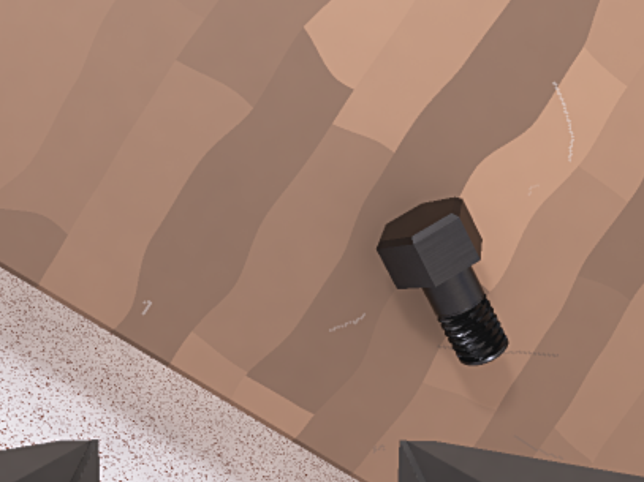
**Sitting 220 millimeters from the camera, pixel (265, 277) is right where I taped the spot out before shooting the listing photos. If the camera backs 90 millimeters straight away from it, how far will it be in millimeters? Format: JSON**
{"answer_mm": 310}

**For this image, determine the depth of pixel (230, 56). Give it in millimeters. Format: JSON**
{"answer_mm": 206}

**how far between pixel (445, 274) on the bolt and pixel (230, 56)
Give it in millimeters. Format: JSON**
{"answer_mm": 85}

